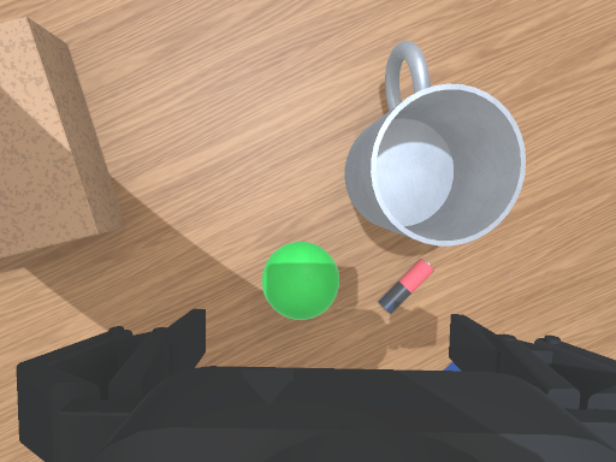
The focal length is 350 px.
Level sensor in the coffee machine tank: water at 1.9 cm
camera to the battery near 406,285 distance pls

28 cm, roughly.

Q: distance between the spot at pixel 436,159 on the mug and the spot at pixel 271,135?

The distance is about 13.2 cm.

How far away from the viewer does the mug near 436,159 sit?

It's about 27.9 cm away.

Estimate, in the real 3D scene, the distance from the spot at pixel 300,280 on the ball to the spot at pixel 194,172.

Looks like 12.1 cm.

